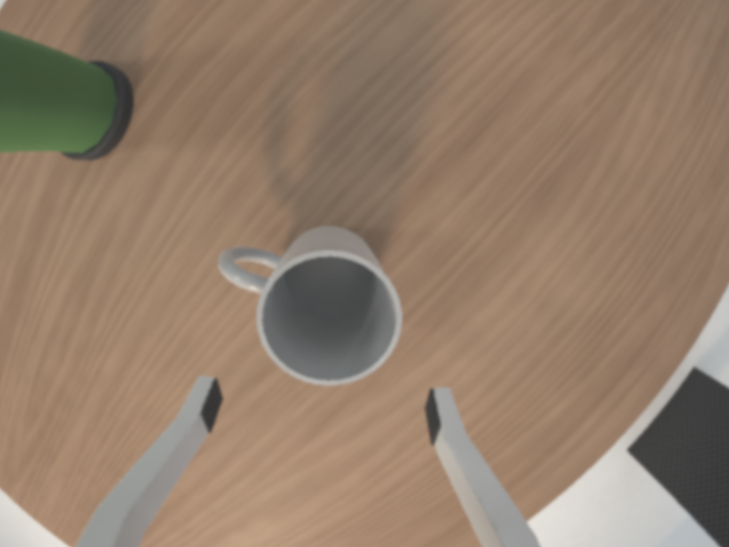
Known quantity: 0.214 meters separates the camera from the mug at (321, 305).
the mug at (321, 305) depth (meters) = 0.214
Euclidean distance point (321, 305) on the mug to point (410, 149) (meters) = 0.107
